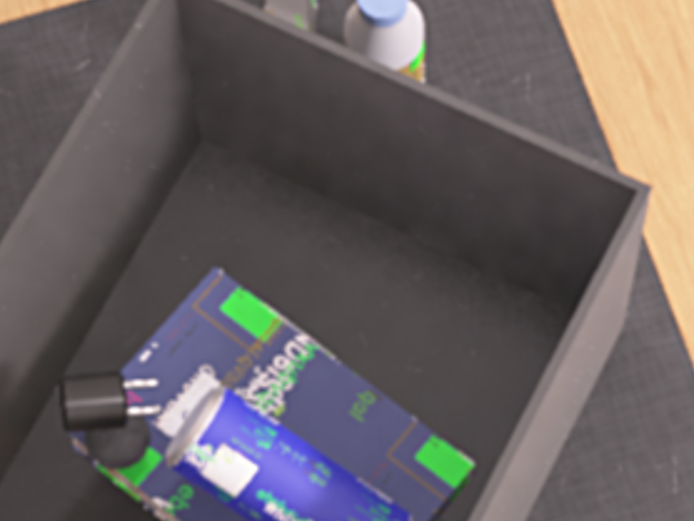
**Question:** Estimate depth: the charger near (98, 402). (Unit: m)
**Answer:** 1.42 m

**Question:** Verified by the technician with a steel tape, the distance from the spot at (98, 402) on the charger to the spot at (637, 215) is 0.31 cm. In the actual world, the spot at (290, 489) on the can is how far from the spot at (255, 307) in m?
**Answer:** 0.15 m

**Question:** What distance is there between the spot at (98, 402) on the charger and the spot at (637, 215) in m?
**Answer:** That 0.31 cm doesn't fit this picture. I'd estimate 0.31 m.

